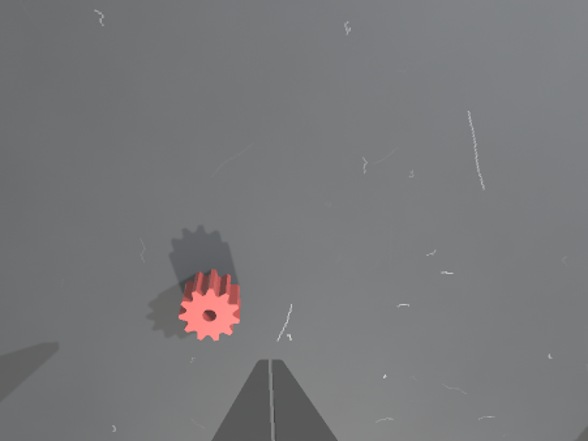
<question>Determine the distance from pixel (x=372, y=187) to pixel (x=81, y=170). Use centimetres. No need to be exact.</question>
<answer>approx. 14cm</answer>
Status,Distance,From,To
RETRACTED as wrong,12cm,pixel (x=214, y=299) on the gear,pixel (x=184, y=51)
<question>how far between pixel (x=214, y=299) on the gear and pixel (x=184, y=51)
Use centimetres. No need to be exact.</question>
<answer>approx. 11cm</answer>
